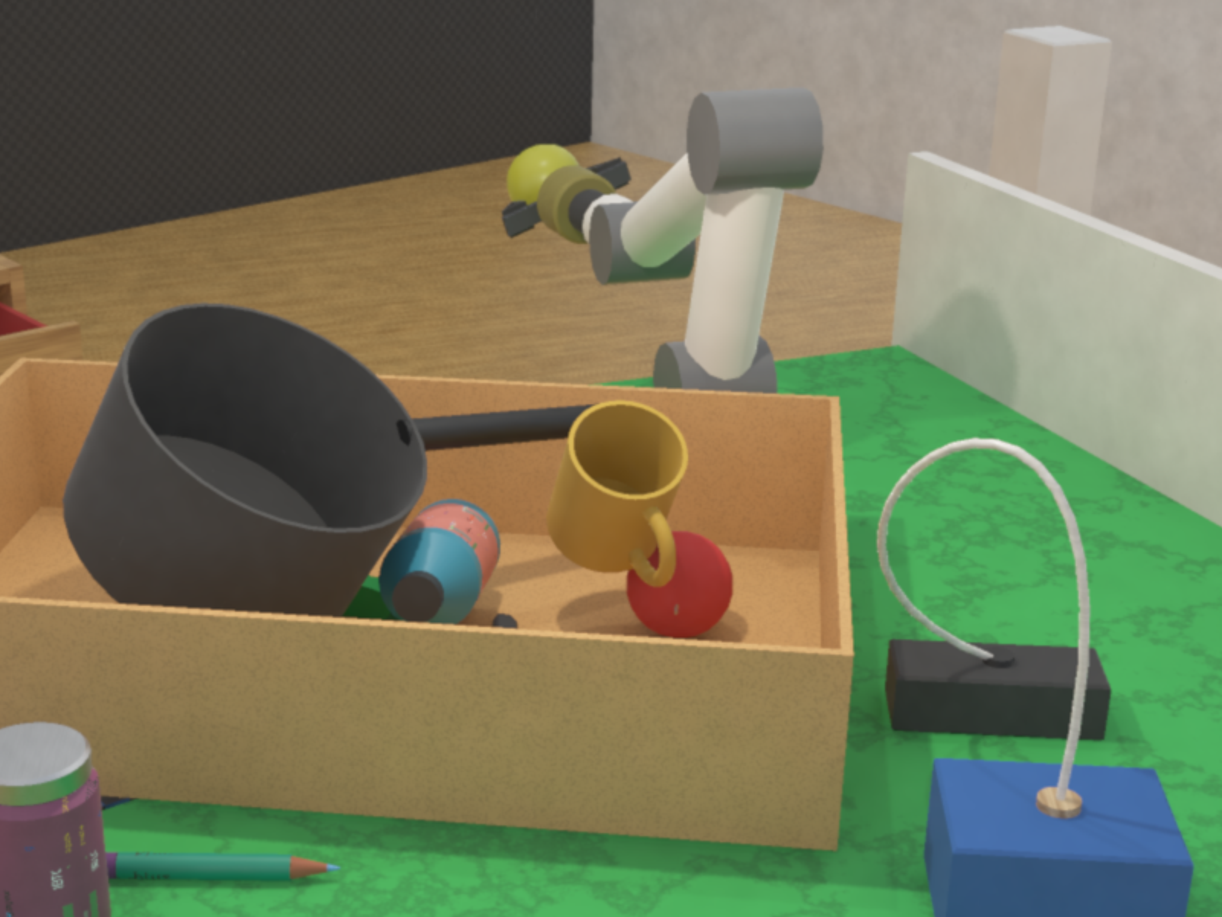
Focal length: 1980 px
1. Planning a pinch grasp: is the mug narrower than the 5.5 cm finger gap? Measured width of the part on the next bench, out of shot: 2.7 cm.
Nope.
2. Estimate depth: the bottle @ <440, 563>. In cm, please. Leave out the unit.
122.3
